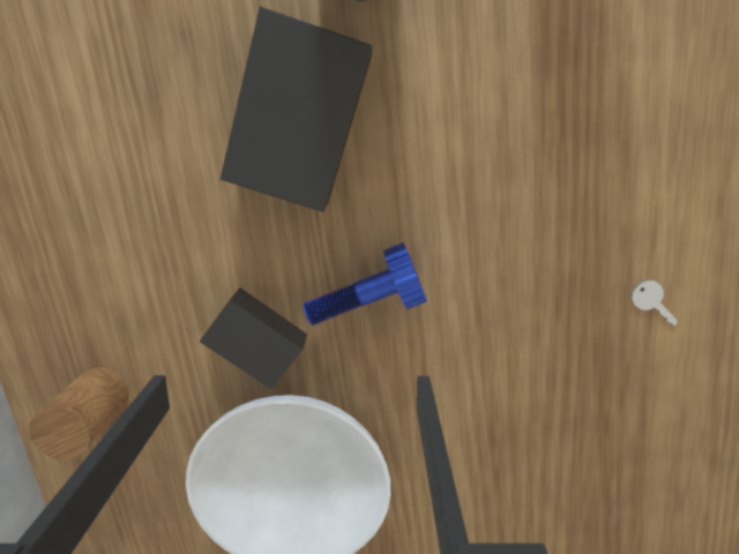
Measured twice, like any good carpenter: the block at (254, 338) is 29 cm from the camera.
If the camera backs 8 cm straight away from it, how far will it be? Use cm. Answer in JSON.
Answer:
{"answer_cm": 37}
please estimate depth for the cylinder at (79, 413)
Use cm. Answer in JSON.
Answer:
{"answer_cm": 27.8}
